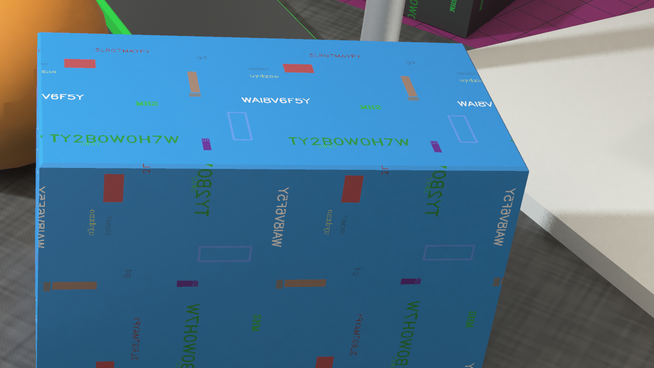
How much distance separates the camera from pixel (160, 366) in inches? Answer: Measured from the camera, pixel (160, 366) is 14.4 inches away.
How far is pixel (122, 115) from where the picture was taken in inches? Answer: The distance between the lens and pixel (122, 115) is 13.7 inches.
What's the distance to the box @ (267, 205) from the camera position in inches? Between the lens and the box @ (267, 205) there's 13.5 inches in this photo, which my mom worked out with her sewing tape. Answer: Relative to the camera, the box @ (267, 205) sits at a depth of 13.5 inches.
